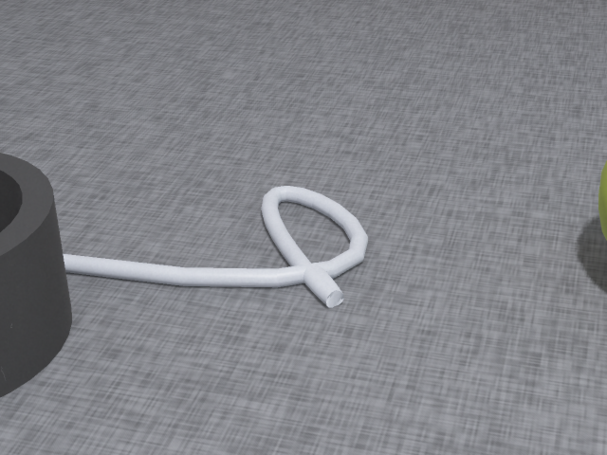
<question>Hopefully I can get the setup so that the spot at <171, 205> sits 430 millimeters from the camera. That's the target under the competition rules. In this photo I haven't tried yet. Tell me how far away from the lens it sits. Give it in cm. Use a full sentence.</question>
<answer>The distance from the camera to the spot at <171, 205> is 44.1 cm.</answer>
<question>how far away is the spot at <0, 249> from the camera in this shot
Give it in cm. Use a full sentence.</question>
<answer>The depth of the spot at <0, 249> is 31.9 cm.</answer>
